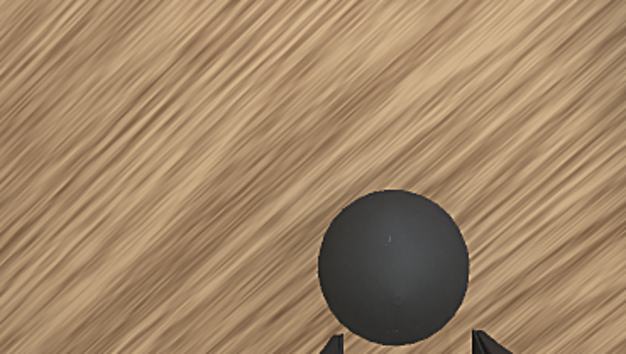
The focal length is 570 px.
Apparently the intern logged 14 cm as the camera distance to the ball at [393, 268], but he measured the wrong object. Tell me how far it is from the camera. 18.7 cm
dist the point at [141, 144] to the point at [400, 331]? 12.8 cm
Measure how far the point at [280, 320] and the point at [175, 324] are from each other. 4.6 cm
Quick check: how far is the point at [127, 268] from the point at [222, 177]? 5.8 cm
